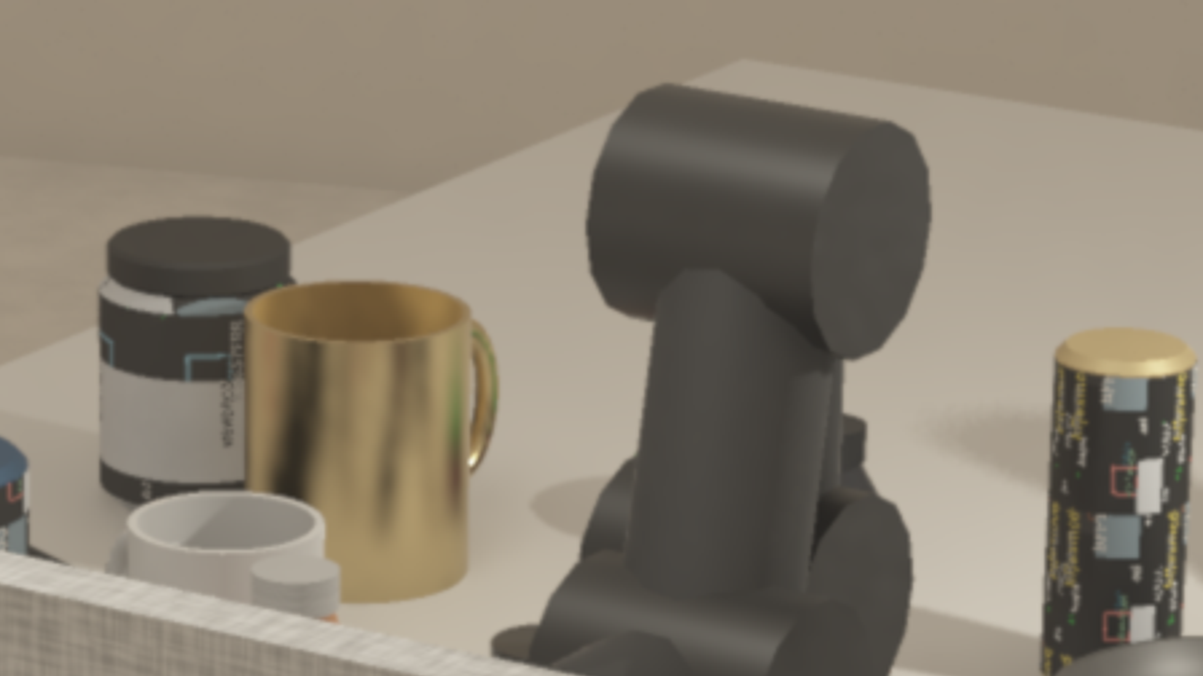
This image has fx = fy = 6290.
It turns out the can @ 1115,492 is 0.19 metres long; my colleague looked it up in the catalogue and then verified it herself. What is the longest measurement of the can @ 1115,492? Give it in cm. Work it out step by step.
Real span = 19.0 cm (as stated)
No estimate is needed, so the answer is 19.0 cm.
